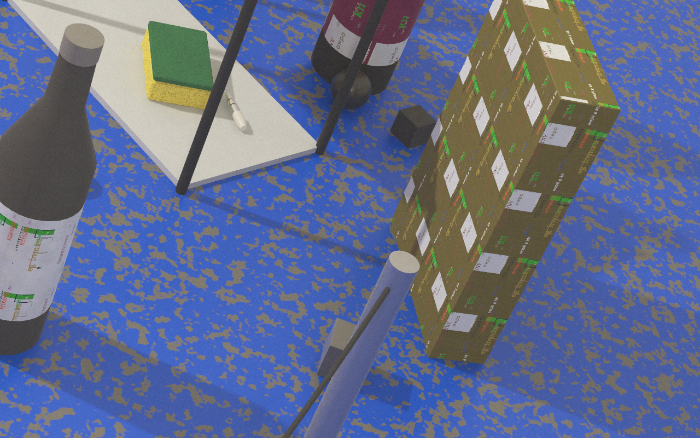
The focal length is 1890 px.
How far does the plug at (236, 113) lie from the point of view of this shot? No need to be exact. The camera is separated from the plug at (236, 113) by 187 centimetres.
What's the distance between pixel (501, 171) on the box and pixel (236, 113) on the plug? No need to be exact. The Euclidean distance from pixel (501, 171) on the box to pixel (236, 113) on the plug measures 35 centimetres.
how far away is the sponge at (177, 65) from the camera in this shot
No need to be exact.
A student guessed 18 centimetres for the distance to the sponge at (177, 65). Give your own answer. The range from the camera to the sponge at (177, 65) is 186 centimetres.
